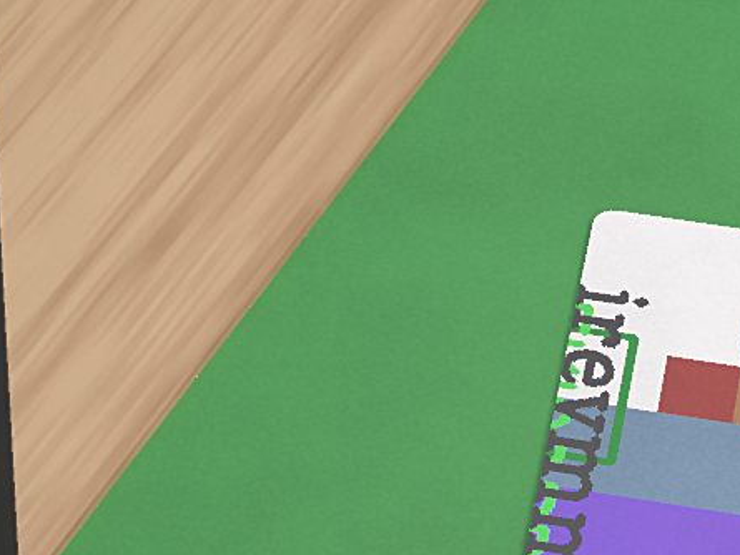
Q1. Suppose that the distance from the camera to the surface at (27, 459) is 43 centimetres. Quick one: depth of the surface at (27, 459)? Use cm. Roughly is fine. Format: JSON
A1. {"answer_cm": 43}

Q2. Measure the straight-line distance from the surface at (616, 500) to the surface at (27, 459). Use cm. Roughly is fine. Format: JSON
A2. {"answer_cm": 6}

